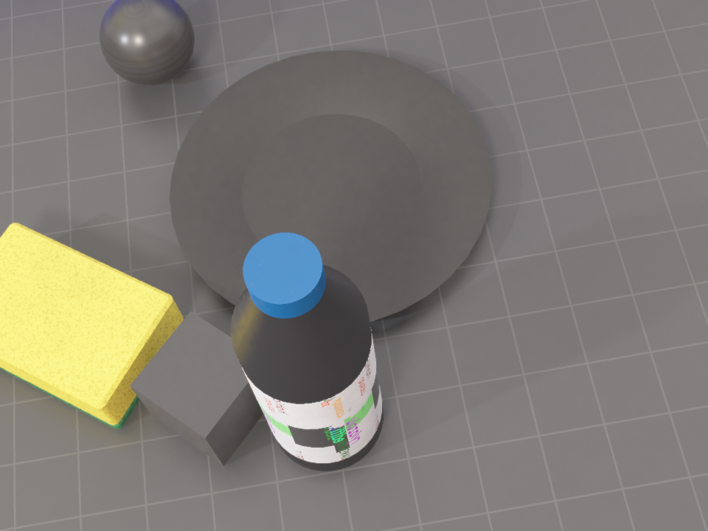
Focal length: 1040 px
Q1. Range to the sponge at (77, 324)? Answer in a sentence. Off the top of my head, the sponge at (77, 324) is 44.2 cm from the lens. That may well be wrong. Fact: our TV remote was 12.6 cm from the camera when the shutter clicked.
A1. Relative to the camera, the sponge at (77, 324) sits at a depth of 53.7 cm.

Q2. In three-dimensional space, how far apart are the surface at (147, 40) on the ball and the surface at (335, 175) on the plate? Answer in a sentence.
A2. The distance from the surface at (147, 40) on the ball to the surface at (335, 175) on the plate is 13.4 cm.

